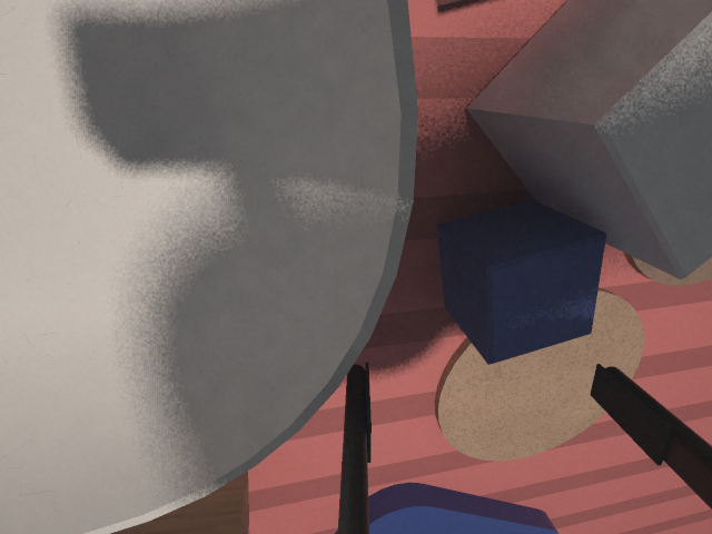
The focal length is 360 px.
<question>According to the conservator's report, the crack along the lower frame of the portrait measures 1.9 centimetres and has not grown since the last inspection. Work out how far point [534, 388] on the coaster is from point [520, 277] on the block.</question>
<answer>9.6 centimetres</answer>
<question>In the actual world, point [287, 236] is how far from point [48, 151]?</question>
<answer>6.1 centimetres</answer>
